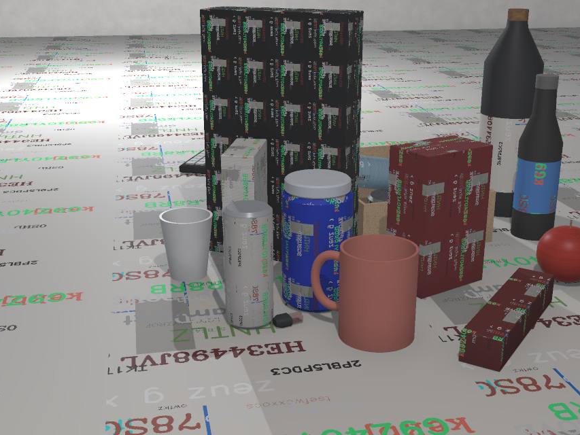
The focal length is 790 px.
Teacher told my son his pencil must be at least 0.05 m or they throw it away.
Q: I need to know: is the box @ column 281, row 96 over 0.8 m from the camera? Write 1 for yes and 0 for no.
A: 1
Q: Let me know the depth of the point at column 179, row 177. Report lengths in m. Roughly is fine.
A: 1.45 m.
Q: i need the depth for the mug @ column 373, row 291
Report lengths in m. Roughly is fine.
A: 0.8 m.
